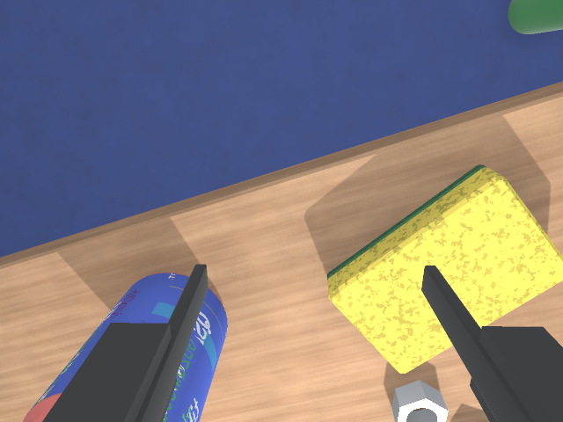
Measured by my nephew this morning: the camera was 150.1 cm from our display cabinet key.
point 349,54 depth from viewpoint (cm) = 82.3
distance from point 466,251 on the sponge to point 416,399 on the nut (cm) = 11.7
